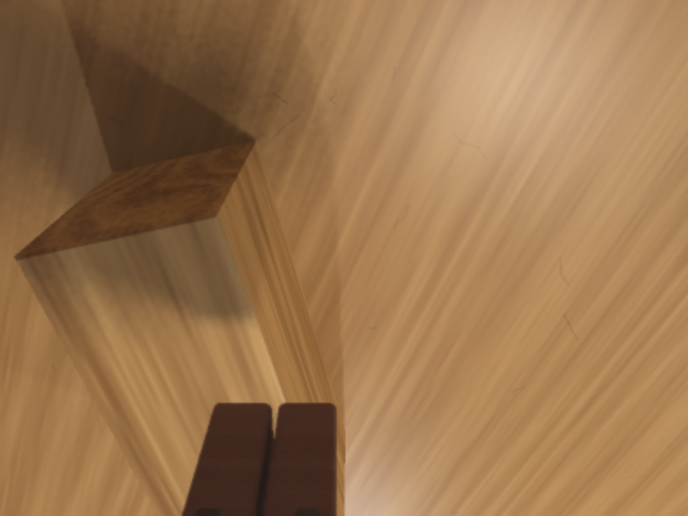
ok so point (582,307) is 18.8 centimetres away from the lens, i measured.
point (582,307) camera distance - 18.8 centimetres
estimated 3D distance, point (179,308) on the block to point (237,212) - 2.5 centimetres
